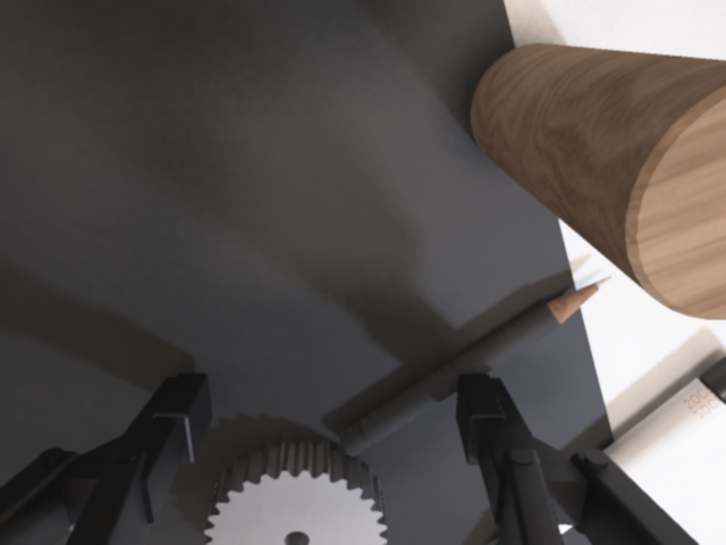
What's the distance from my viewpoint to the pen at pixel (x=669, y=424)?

6.1 inches

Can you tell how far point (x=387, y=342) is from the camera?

5.9 inches

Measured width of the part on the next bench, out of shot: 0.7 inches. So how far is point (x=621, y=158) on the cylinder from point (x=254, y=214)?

3.5 inches

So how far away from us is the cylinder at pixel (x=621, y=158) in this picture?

2.4 inches

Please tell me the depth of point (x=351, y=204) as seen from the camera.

5.2 inches

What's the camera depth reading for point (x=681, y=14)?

4.8 inches

